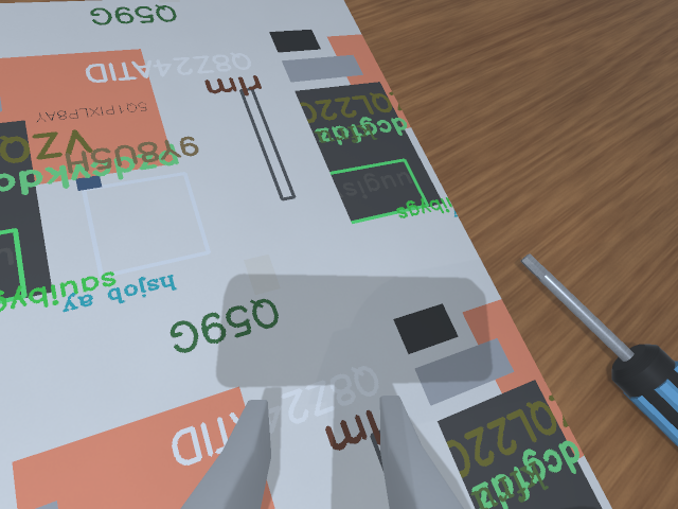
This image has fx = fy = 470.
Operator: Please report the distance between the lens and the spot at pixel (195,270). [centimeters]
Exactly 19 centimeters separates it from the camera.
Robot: 19
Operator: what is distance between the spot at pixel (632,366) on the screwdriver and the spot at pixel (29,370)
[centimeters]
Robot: 23
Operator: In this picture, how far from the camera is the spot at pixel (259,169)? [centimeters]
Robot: 21.9
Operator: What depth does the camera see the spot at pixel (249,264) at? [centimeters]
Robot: 19.7
